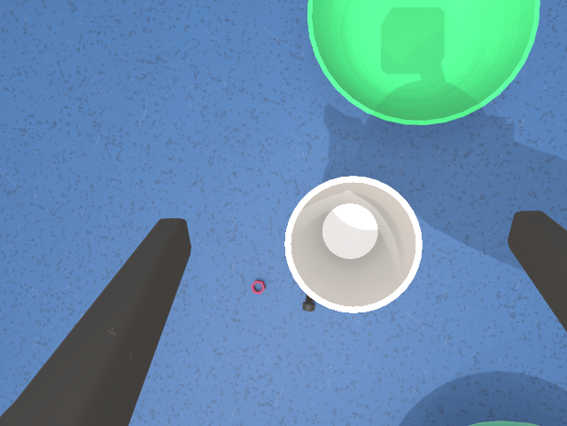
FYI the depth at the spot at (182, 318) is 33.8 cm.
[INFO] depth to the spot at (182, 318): 33.8 cm.
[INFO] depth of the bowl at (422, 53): 30.3 cm.
